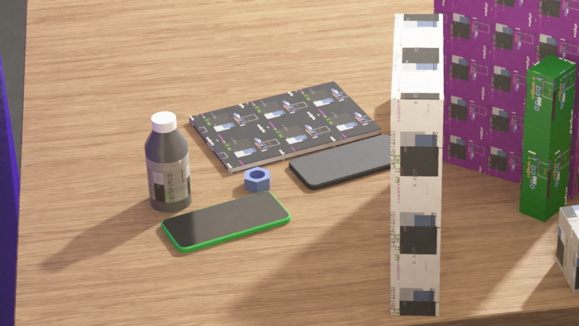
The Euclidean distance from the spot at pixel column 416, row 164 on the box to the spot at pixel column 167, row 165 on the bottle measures 0.4 m.
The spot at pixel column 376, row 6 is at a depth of 2.4 m.
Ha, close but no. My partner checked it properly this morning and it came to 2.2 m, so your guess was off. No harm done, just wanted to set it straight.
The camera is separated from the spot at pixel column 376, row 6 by 2.2 m.
